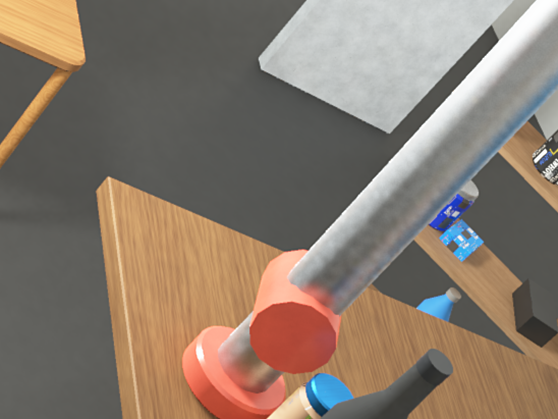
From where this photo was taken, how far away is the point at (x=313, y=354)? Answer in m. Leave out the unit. 1.57
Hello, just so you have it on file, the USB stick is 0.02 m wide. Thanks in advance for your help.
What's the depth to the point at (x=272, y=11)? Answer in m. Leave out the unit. 4.75
